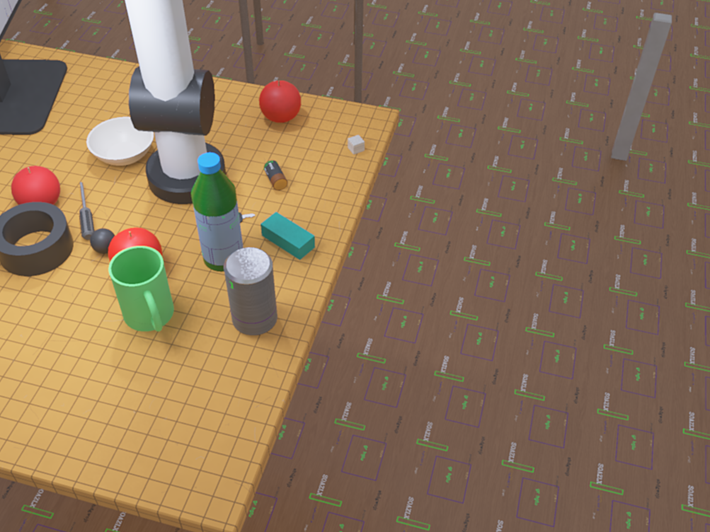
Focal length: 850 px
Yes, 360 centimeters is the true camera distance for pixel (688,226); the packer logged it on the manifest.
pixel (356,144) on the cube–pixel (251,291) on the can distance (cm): 58.4
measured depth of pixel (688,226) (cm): 360
